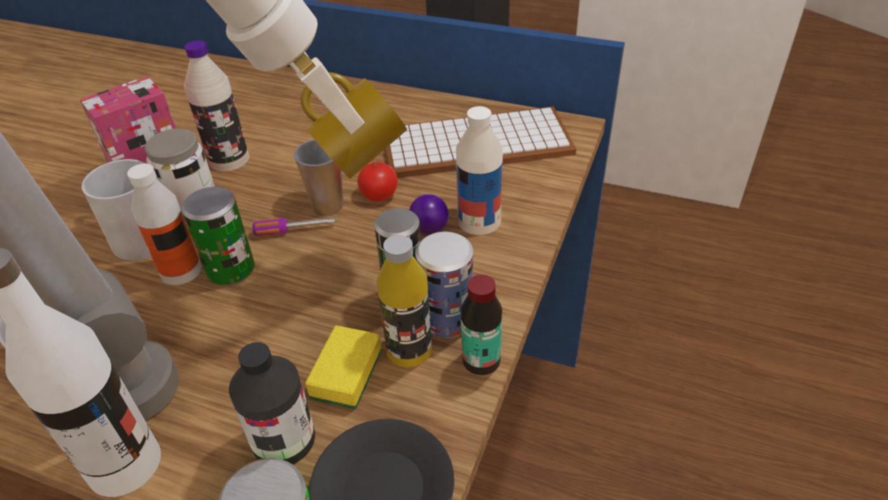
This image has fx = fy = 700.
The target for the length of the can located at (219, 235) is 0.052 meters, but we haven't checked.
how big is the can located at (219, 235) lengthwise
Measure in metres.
0.132 meters

